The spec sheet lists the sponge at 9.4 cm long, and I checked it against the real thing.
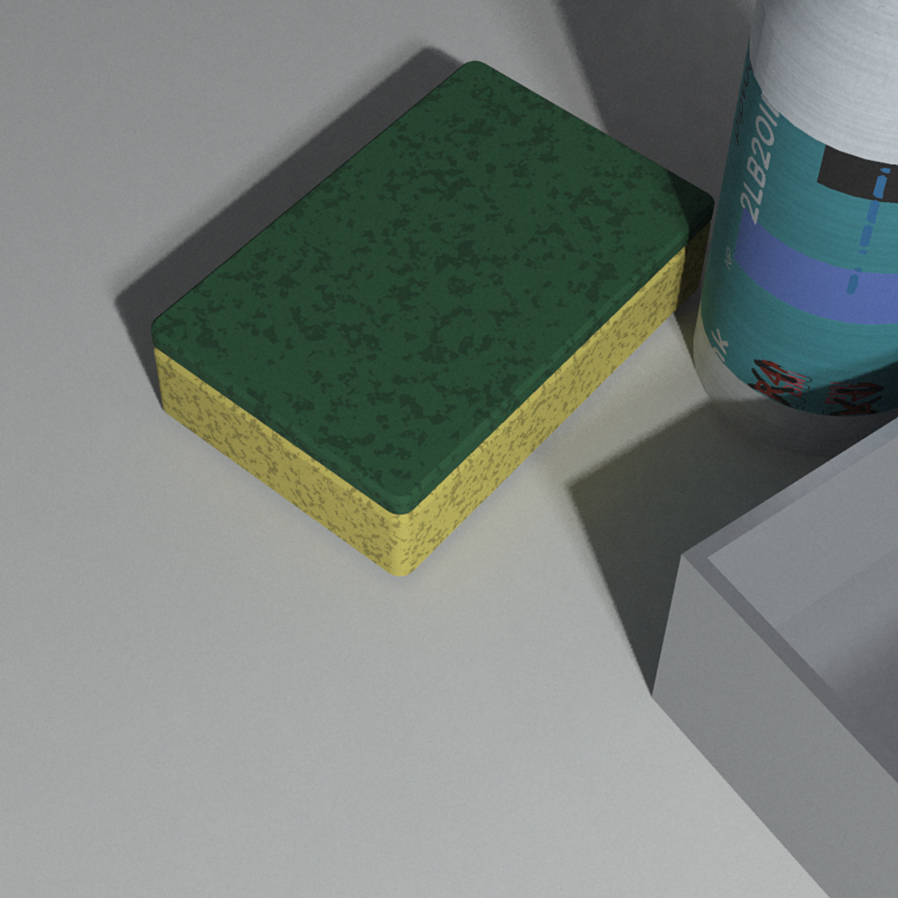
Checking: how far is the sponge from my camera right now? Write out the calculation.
True span ≈ 9.4 cm (your figure)
Edges: (253, 475), (600, 130)
Apparent span = √((600 - 253)² + (475 - 130)²) = 489 px
Focal length ≈ 1990 px
Distance from the camera = focal length · true span / apparent span = 1990 · 9.4 / 489 = 38.3 cm
